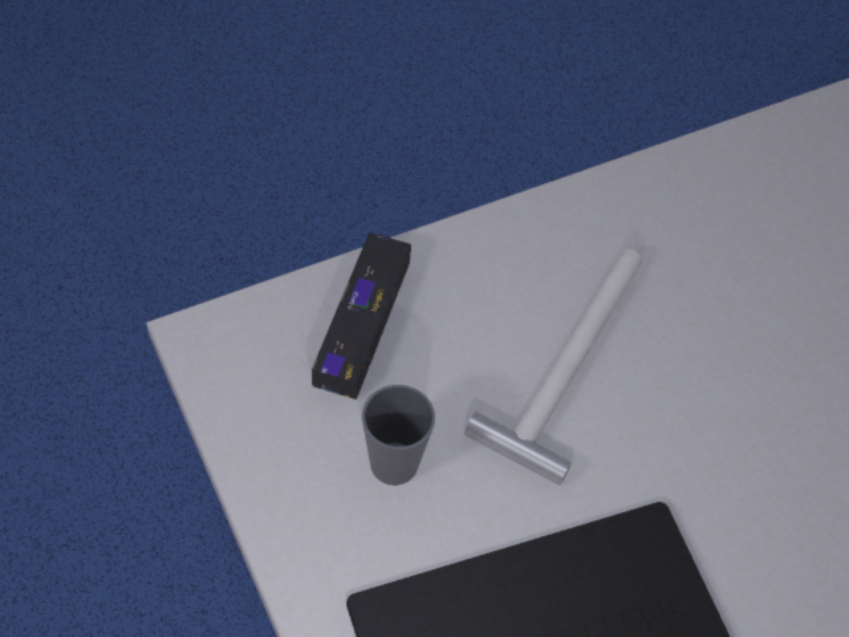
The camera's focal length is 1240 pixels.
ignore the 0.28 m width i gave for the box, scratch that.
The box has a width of 0.05 m.
